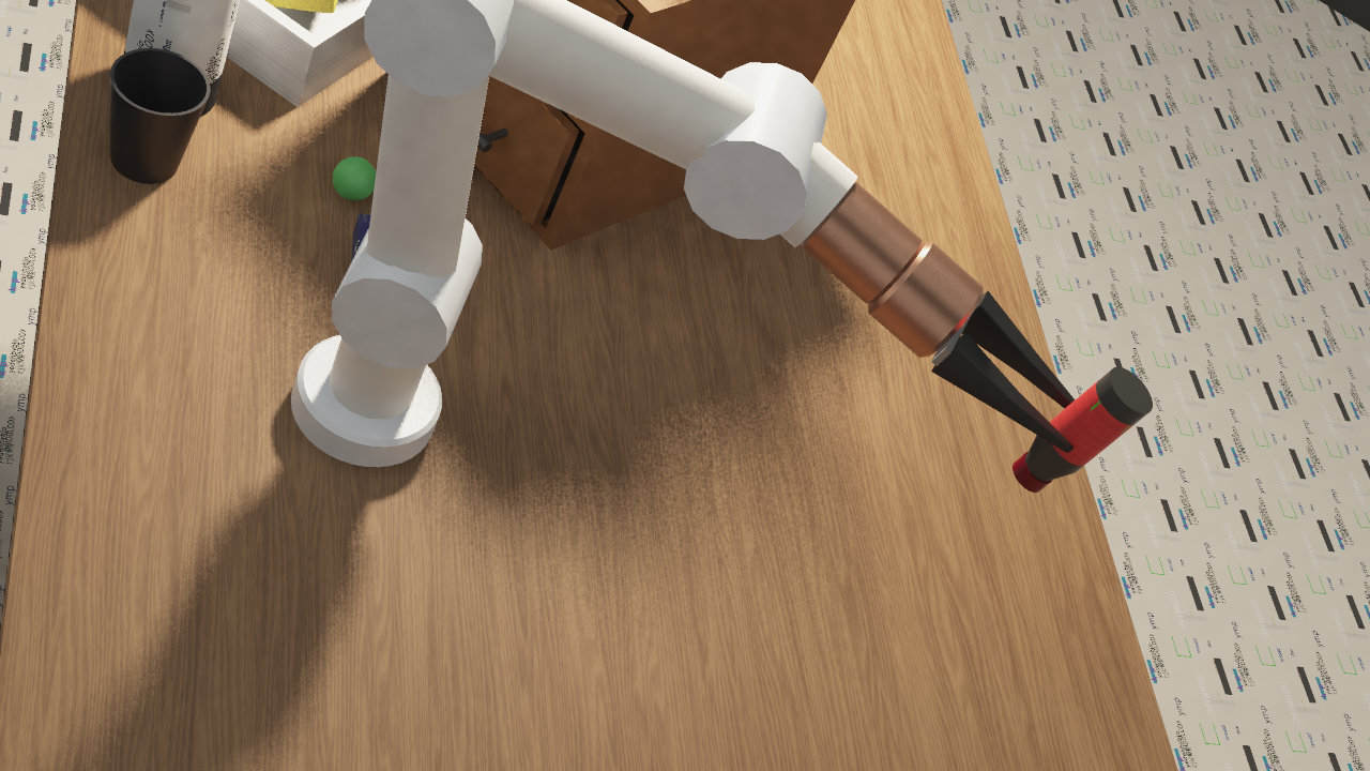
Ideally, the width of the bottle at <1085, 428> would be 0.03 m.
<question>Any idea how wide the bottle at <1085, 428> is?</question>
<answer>0.04 m</answer>
